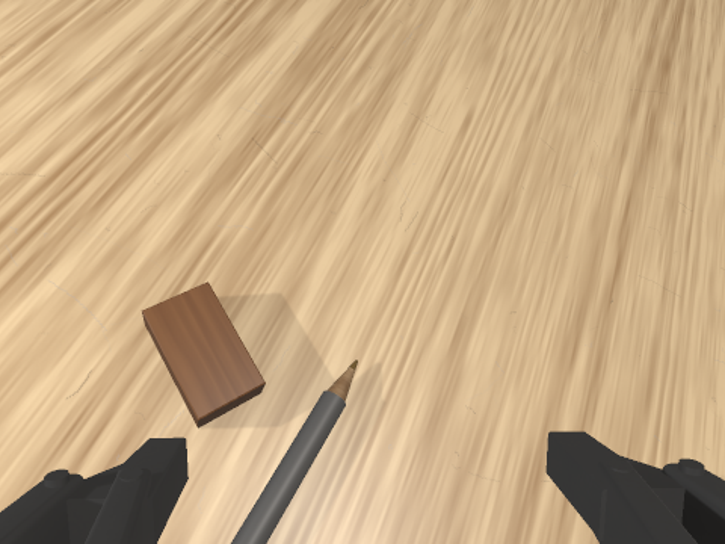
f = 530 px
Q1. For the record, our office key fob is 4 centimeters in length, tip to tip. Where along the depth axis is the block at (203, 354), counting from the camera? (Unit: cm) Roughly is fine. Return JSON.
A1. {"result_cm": 22}

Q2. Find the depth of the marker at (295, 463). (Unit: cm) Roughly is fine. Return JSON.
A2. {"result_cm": 22}

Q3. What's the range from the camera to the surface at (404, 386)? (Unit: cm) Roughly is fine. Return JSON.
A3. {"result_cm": 26}

